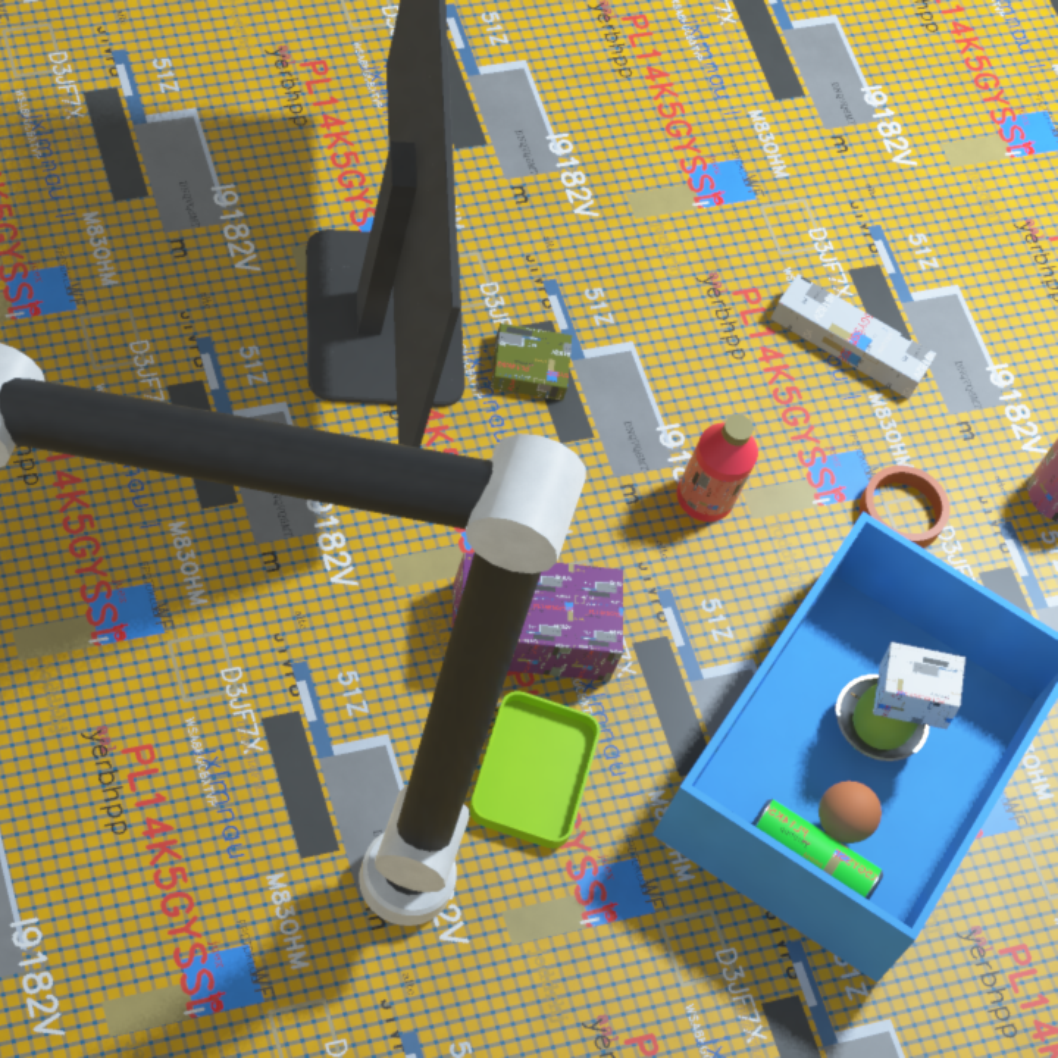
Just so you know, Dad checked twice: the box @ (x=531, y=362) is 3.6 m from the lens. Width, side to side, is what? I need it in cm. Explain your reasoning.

Depth ≈ 360.0 cm, as given
Edge pixels: (494, 355), (568, 368)
Size in pixels = √((568 - 494)² + (368 - 355)²) = 75 px
Focal length ≈ 2630 px
Real size = depth × size in pixels / focal length = 360.0 × 75 / 2630 = 10.3 cm
